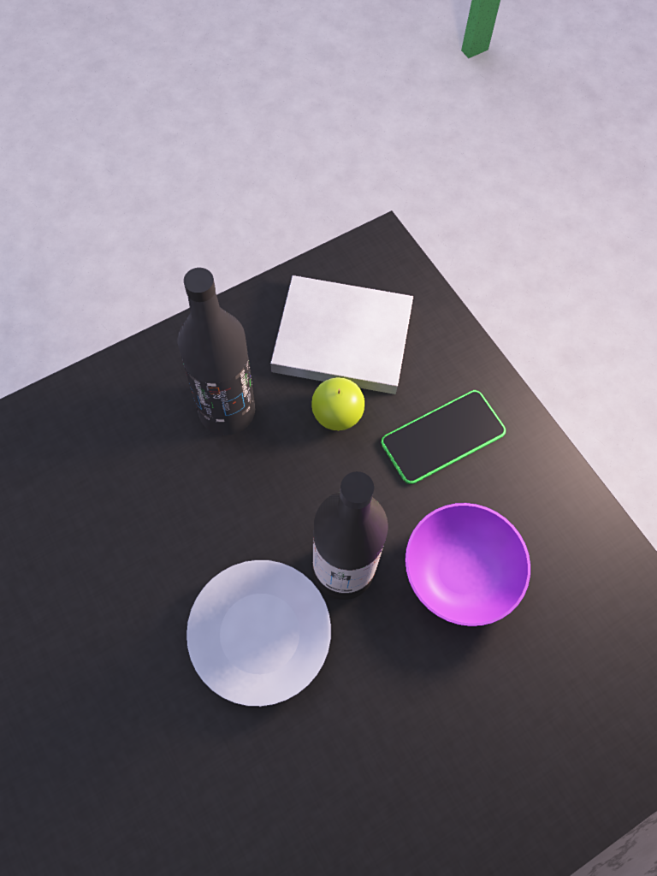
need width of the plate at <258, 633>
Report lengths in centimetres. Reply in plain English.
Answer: The plate at <258, 633> has a width of 16.8 centimeters.
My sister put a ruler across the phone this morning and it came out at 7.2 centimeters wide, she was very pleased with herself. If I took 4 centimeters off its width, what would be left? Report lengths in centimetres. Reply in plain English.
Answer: Going by the figure you gave, it's 3.2 centimeters.
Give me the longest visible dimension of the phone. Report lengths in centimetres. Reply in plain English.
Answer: The overall length of the phone works out to 15.2 centimeters.
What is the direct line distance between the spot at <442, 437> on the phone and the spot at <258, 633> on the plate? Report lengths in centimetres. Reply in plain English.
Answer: As the crow flies, the spot at <442, 437> on the phone to the spot at <258, 633> on the plate is 34 centimeters.
